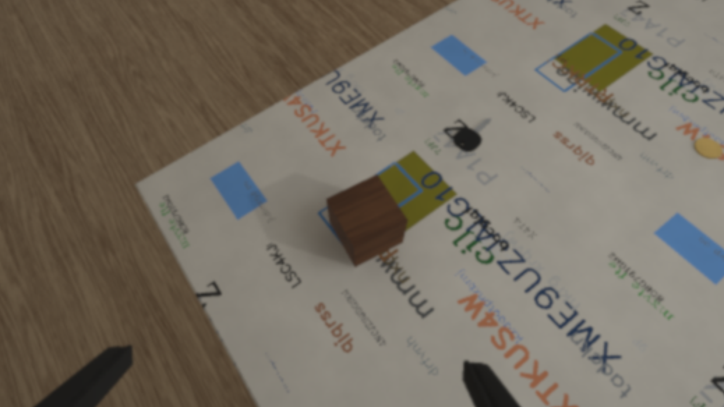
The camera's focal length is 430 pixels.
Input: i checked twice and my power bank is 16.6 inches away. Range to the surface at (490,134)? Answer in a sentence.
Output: Measured from the camera, the surface at (490,134) is 17.5 inches away.
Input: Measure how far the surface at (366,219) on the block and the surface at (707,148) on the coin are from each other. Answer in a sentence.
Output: The segment joining the surface at (366,219) on the block and the surface at (707,148) on the coin has a length of 13.6 inches.
